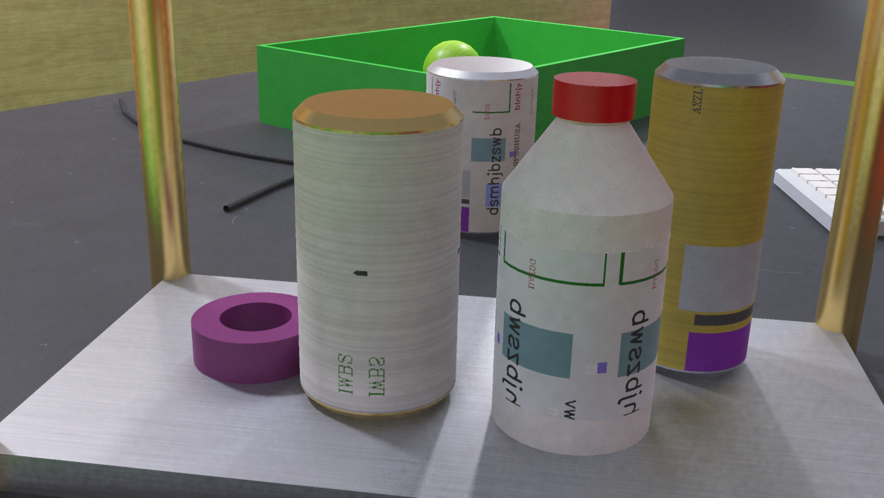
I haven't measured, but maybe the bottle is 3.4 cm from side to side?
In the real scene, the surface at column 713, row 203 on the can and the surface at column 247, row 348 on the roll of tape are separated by 20.3 cm, point to point.
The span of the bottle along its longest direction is 14.3 cm.
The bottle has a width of 6.2 cm.
